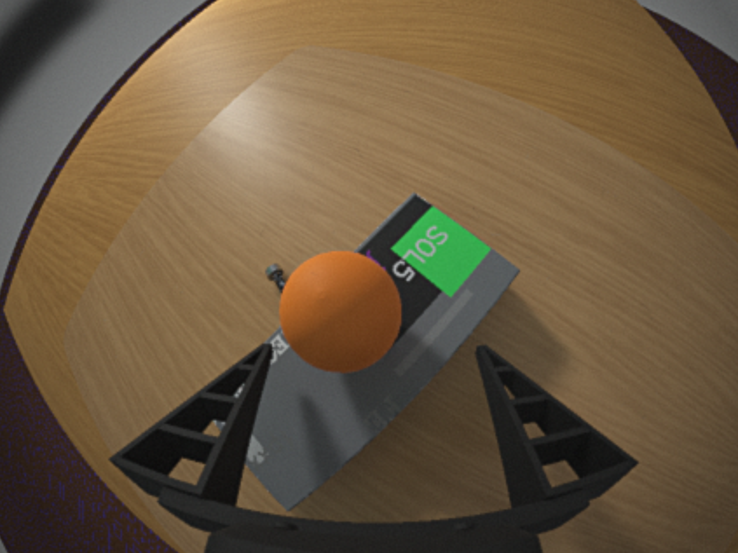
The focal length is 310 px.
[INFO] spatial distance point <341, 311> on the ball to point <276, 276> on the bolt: 0.083 m
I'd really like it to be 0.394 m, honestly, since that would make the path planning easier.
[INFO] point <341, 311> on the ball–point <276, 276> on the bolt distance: 0.083 m
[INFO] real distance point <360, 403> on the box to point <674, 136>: 0.318 m
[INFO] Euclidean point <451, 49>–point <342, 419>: 0.292 m
